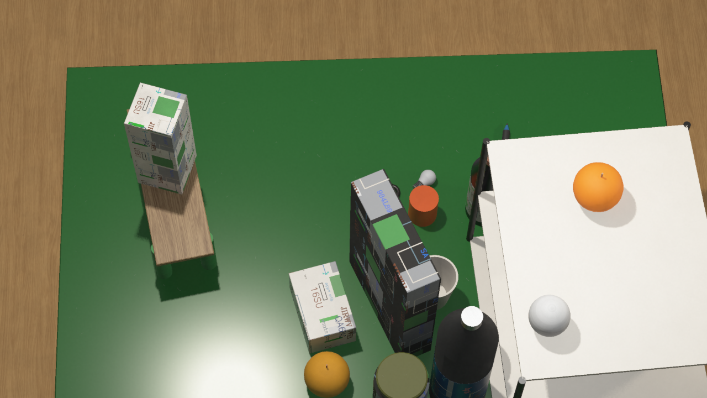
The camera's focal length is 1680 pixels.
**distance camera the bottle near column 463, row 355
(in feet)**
7.7 feet

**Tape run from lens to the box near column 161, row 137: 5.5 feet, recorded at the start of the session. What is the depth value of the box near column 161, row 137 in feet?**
5.5 feet

